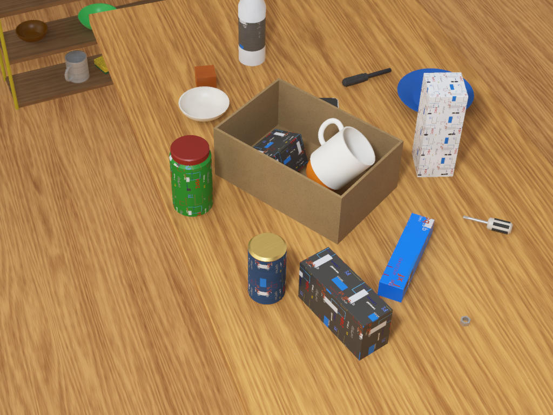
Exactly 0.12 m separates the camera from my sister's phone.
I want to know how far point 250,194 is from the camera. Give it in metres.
Depth: 1.97 m.
